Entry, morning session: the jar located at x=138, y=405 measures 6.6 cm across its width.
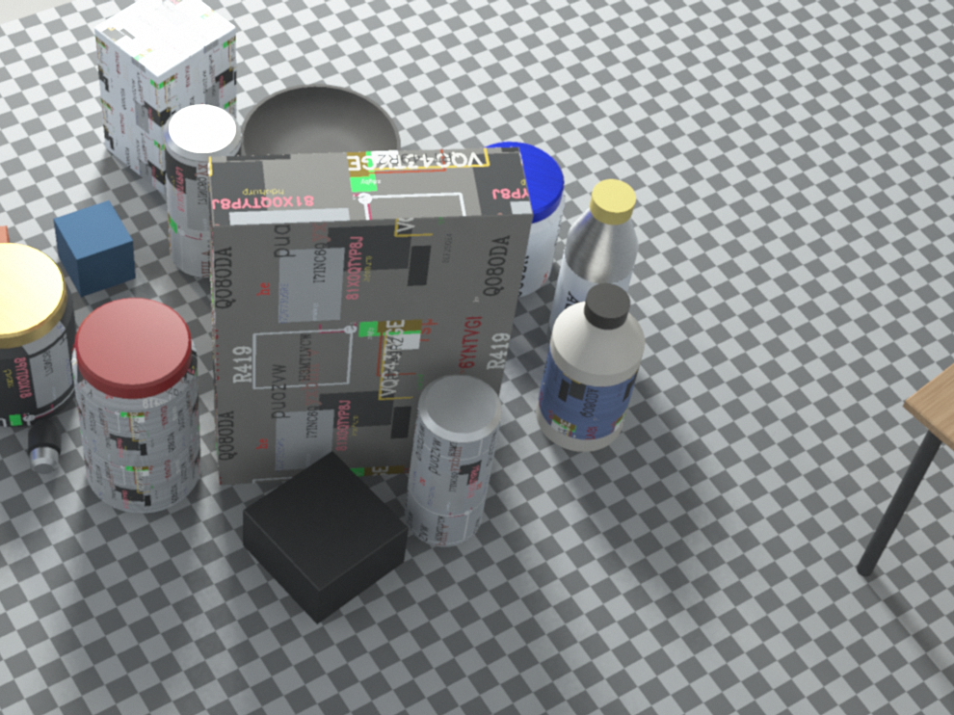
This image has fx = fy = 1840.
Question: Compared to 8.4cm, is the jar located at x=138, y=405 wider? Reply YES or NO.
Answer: NO

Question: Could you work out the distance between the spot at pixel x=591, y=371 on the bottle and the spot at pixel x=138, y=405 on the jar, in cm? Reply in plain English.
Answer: It comes to 26.9cm.

